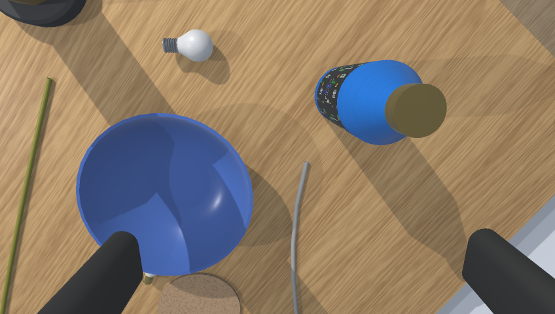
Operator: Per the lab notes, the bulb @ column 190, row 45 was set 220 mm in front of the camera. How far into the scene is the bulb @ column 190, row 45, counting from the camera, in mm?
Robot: No need to estimate: it's 220 mm.
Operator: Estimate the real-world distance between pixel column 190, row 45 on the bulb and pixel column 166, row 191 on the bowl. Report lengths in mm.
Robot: I get 122 mm.
